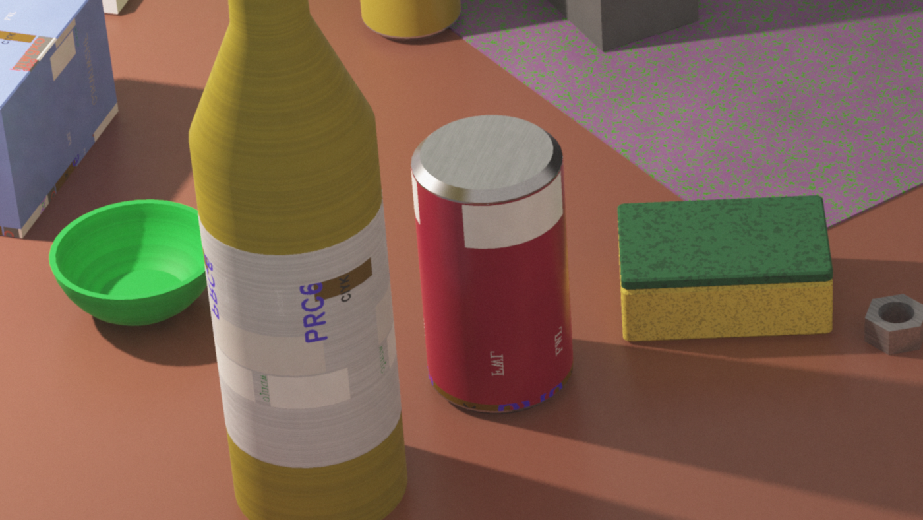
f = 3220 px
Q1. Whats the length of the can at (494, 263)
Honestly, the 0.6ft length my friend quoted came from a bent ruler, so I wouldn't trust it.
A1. 0.4ft

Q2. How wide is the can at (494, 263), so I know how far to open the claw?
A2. 0.2ft

